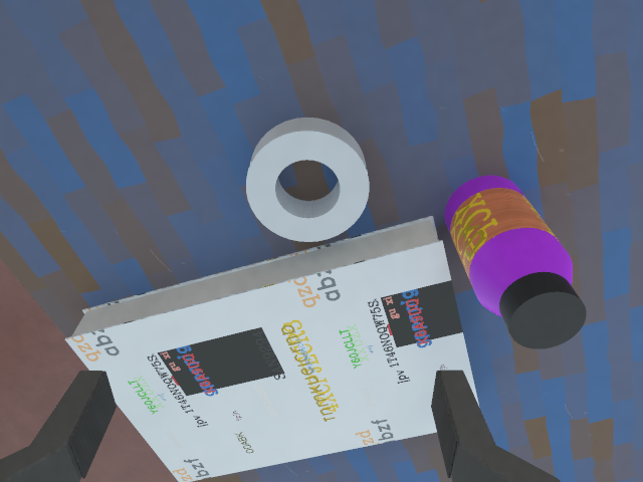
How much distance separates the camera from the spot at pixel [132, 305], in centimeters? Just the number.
30.1
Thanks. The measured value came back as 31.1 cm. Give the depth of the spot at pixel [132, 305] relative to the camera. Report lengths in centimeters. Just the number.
31.1
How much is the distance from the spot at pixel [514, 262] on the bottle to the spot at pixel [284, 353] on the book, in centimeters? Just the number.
15.2
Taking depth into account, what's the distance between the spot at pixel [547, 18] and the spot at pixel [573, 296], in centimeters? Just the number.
12.9
